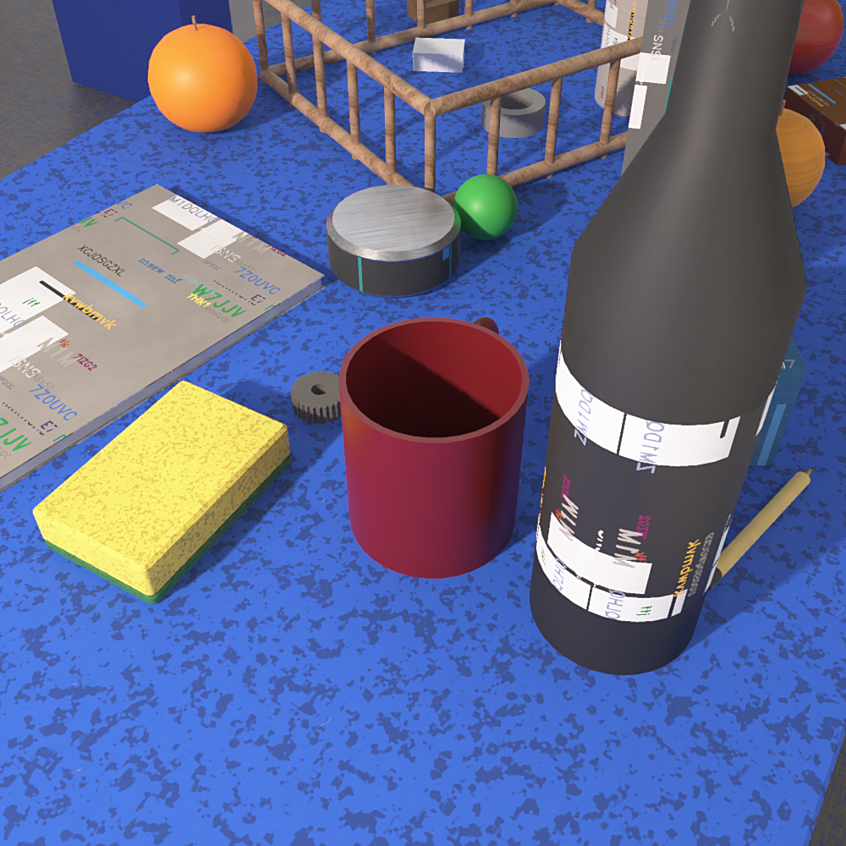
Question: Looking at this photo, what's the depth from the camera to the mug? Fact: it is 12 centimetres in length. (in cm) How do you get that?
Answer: True span = 12.0 cm, as given
Opposite edges: (433, 317), (433, 578)
Span in the image = 578 − 317 = 261 px
Focal length ≈ 990 px
Distance = focal length × true span / span in the image = 990 × 12.0 / 261 = 45.5 cm
